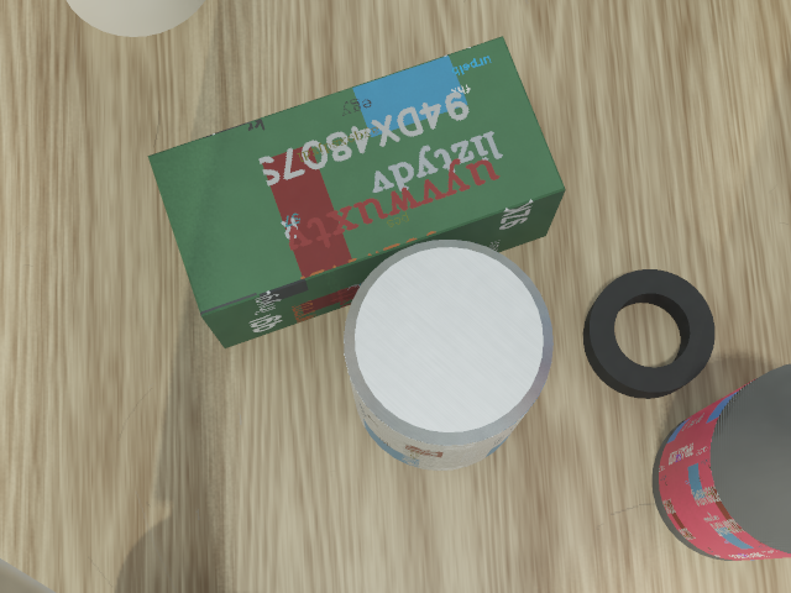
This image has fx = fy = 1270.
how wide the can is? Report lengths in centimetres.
7.3 centimetres wide.
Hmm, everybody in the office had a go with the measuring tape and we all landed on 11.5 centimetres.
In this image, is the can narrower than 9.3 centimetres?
No.
